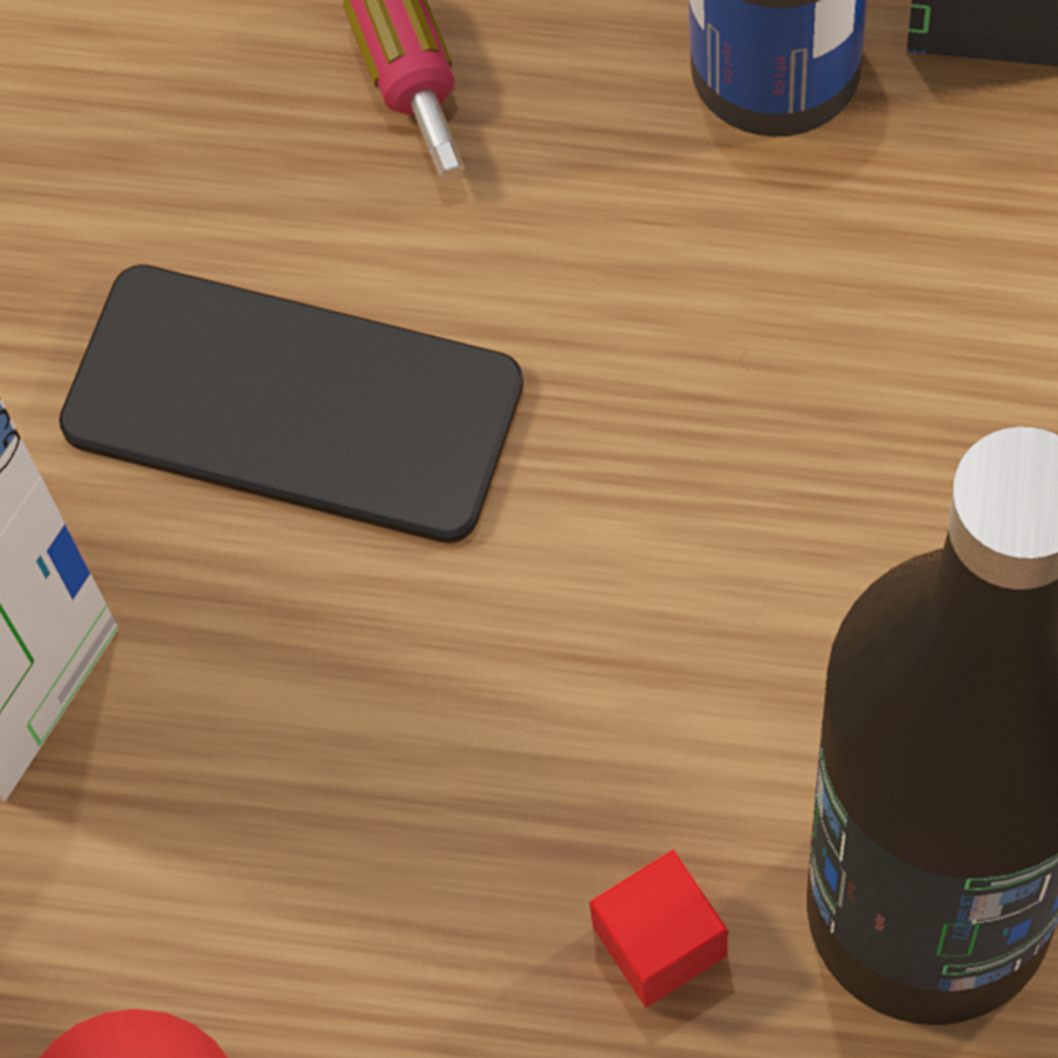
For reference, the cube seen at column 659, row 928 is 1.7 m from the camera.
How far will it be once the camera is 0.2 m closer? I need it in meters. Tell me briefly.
It works out to 1.5 m.
